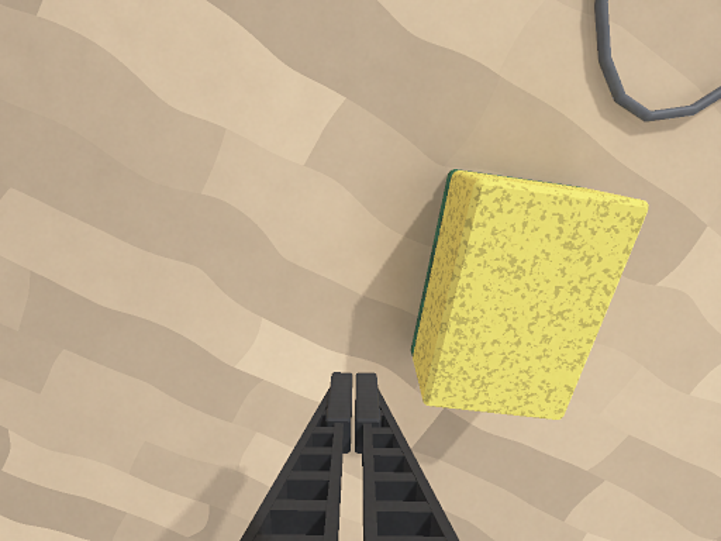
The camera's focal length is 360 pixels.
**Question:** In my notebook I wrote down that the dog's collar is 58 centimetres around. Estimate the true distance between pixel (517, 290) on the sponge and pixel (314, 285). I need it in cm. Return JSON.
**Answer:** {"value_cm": 8.6}

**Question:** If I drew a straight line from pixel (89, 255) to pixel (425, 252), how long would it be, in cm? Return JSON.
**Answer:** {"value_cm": 15}

